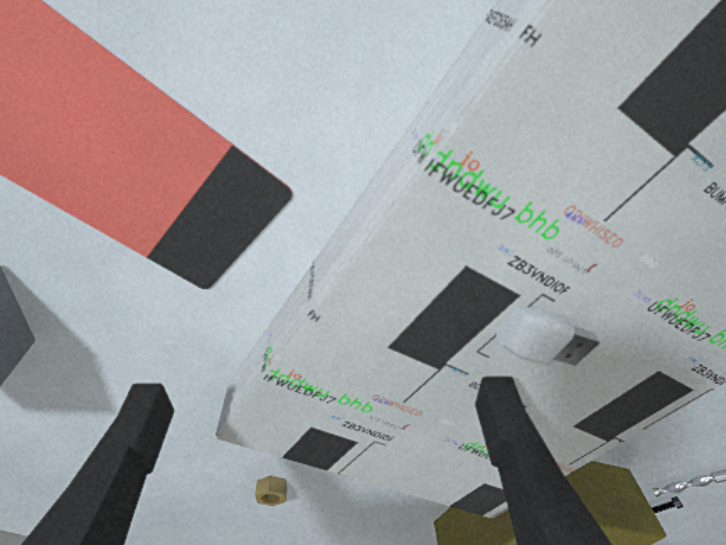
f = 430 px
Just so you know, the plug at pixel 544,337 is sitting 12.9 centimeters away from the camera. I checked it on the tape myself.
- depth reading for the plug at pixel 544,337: 12.9 centimeters
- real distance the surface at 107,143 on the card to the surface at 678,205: 15.9 centimeters
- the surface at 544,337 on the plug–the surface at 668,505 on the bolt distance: 23.9 centimeters
